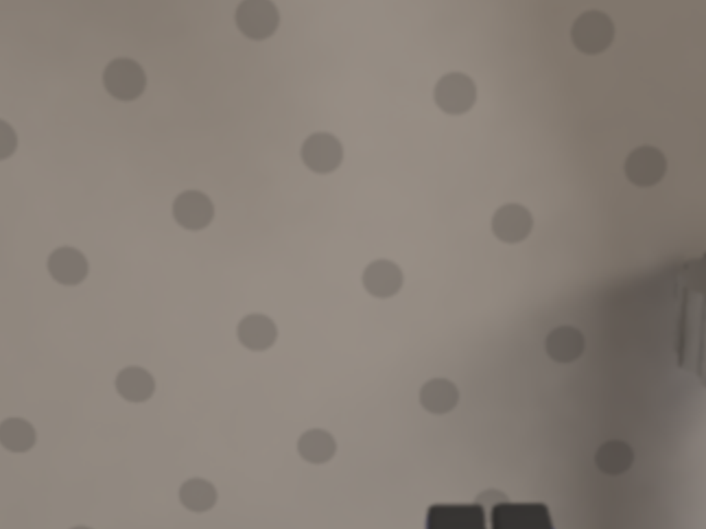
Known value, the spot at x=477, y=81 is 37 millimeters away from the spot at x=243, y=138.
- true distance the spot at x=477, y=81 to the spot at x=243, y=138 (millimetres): 37
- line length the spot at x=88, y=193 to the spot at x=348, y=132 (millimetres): 42
